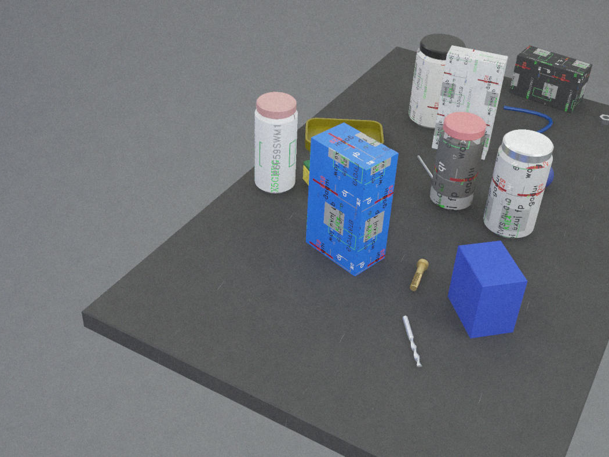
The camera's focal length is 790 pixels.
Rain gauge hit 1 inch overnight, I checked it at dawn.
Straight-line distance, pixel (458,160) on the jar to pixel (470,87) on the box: 7 inches.
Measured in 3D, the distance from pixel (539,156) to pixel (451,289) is 9 inches.
